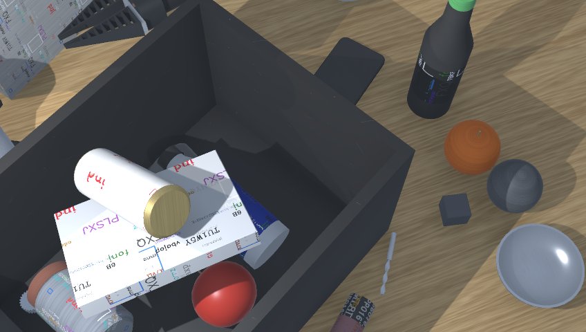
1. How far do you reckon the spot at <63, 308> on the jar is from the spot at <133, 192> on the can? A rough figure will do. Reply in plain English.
My estimate is 0.18 m.
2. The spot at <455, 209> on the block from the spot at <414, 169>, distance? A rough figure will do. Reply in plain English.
approx 0.09 m
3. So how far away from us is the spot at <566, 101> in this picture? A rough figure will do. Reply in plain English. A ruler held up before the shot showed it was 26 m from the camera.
It looks closer to 1.01 m, so I'd double-check that 26 m.
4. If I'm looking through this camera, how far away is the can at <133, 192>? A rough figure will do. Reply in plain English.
Around 0.69 m.
